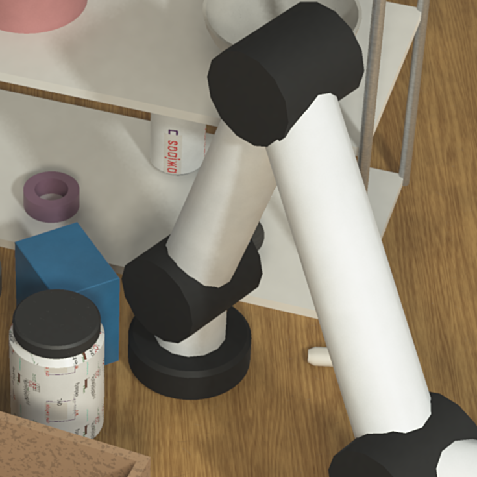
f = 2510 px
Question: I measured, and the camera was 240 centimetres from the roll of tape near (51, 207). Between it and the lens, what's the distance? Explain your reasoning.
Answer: Distance = 240.0 cm (given)
So the depth is 240.0 cm.
